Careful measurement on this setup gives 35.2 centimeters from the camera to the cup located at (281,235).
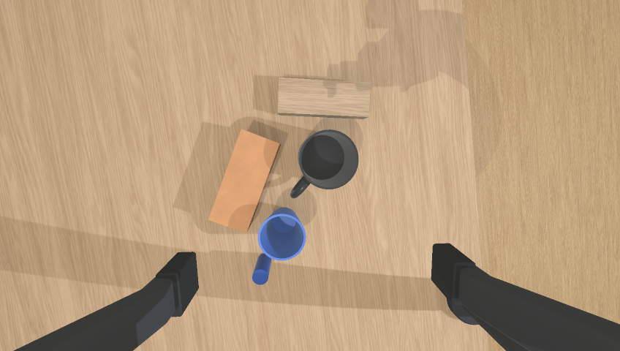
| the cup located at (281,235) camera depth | 35.2 centimeters |
